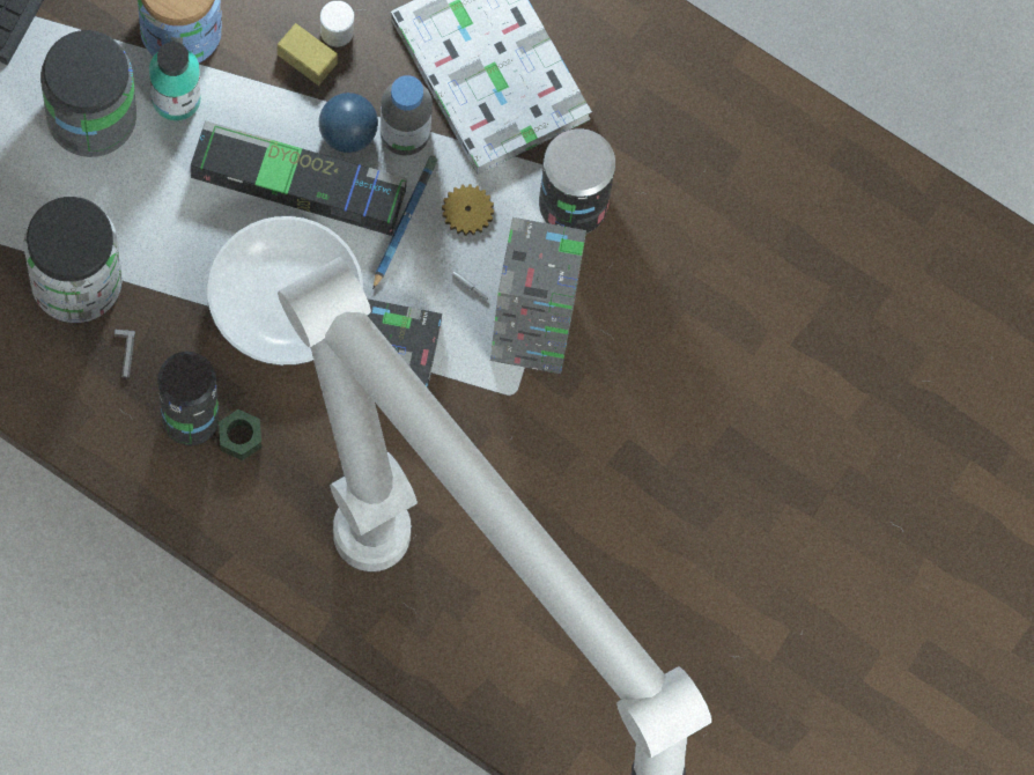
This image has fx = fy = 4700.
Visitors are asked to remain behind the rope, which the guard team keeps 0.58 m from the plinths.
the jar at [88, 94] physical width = 0.08 m
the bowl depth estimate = 4.43 m
